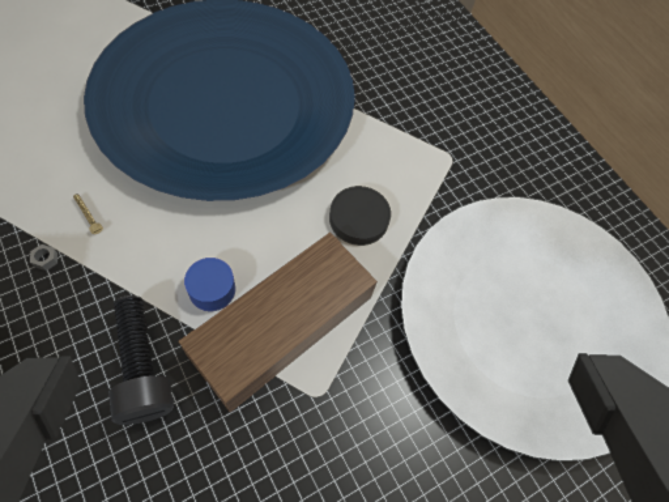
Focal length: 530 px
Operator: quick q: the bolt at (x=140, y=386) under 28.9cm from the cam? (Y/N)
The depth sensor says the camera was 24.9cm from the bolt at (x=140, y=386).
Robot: Y
